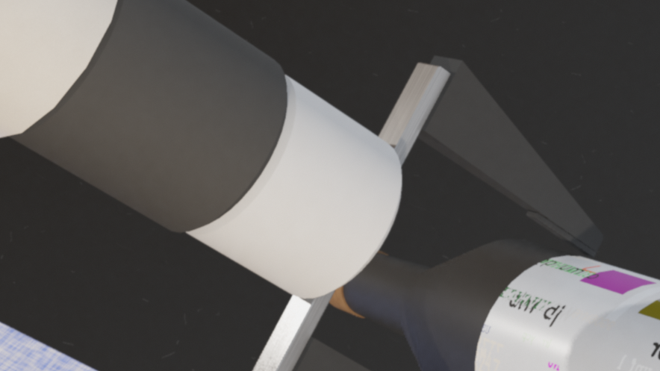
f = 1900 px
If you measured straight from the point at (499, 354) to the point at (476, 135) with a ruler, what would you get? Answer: 8 centimetres
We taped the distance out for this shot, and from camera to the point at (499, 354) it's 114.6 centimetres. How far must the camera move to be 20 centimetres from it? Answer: 94.6 centimetres
